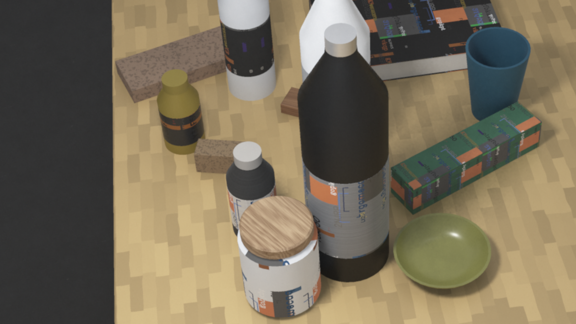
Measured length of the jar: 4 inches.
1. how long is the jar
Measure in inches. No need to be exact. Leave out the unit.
4
